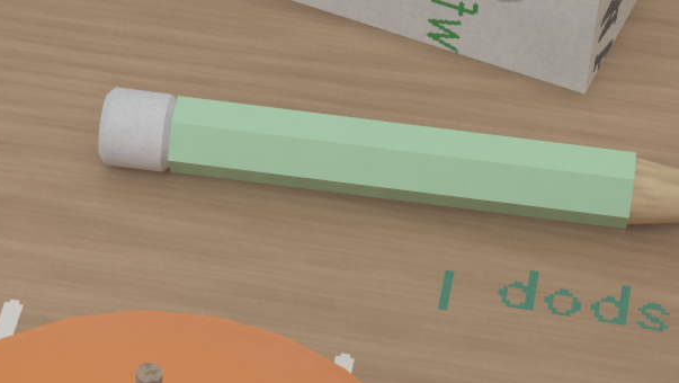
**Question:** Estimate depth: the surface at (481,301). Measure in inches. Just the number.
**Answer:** 15.2

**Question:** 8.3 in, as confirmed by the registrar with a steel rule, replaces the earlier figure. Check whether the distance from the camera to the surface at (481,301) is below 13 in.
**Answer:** yes

